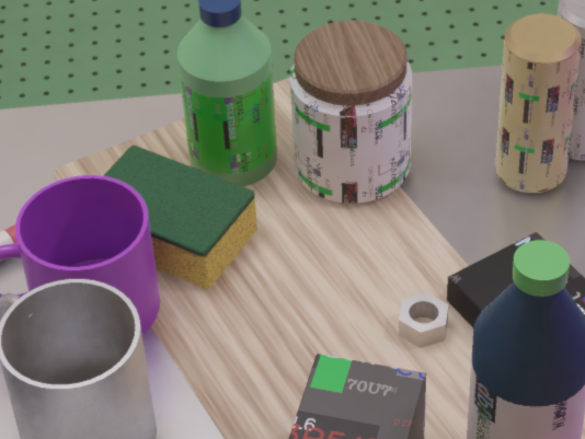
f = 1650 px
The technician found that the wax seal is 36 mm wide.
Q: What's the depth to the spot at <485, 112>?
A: roughly 1305 mm
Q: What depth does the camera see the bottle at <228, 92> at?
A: roughly 1187 mm
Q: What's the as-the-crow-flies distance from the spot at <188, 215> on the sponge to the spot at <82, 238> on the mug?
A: roughly 79 mm
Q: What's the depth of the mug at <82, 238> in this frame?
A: roughly 1186 mm
